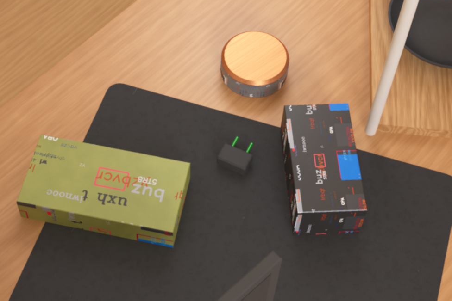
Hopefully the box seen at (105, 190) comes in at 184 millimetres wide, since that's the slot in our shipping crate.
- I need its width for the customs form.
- Around 97 millimetres.
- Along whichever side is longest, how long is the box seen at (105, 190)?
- Around 182 millimetres.
